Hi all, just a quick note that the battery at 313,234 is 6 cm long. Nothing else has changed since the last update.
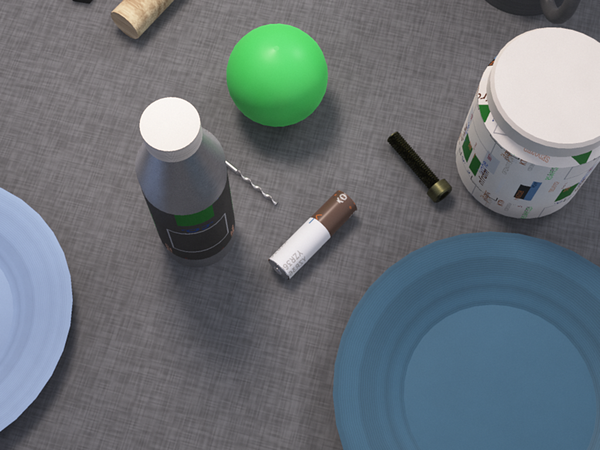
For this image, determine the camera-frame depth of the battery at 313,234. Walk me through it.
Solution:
True span = 6.0 cm (given)
Edge pixels: (276, 271), (350, 197)
Apparent span = √((350 − 276)² + (271 − 197)²) = 105 px
Focal length ≈ 910 px
Distance = focal length × true span / apparent span = 910 × 6.0 / 105 = 52.0 cm
